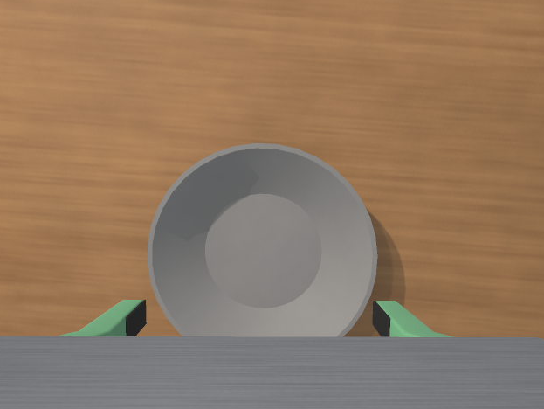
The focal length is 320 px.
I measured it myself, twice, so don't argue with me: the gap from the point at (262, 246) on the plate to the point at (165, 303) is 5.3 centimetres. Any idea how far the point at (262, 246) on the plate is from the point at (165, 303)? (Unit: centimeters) 5.3 cm
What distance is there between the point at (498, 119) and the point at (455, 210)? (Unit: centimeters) 4.8 cm
